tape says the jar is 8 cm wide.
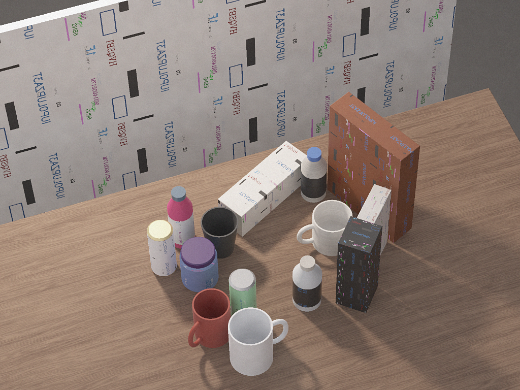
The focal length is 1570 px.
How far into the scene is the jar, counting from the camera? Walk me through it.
True size = 8.0 cm (your figure)
Opposite edges: (180, 266), (217, 262)
Apparent size = √((217 − 180)² + (266 − 262)²) = 37 px
Depth = focal length × true size / apparent size = 1570 × 8.0 / 37 = 339.5 cm
